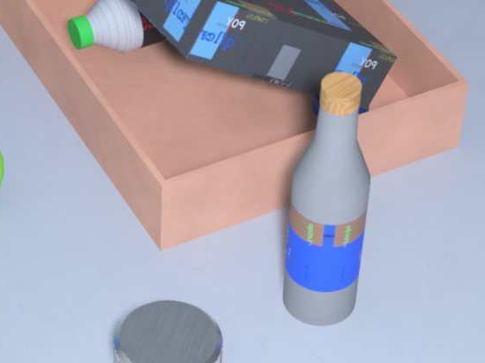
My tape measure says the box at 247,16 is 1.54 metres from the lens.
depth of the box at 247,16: 1.54 metres
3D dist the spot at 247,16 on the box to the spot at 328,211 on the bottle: 0.2 metres
